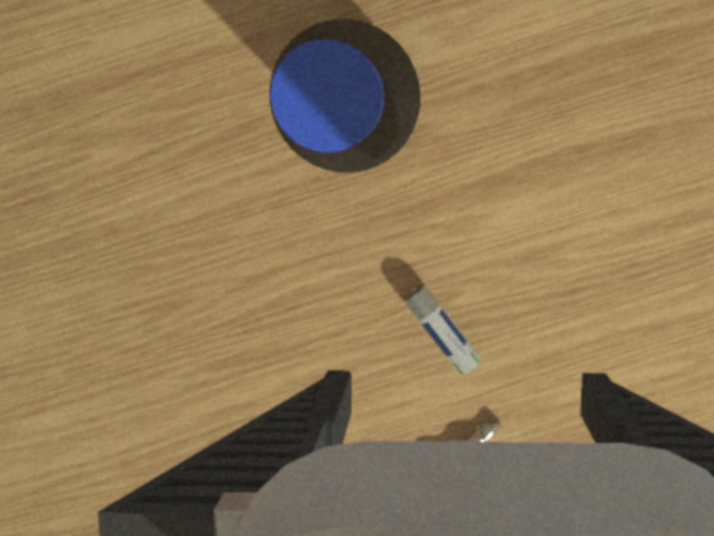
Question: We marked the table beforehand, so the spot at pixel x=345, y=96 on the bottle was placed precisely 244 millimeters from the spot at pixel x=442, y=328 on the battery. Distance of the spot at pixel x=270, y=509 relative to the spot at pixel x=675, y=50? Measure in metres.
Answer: 0.409

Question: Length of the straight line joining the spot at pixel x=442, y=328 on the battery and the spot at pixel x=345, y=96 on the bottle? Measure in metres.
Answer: 0.244

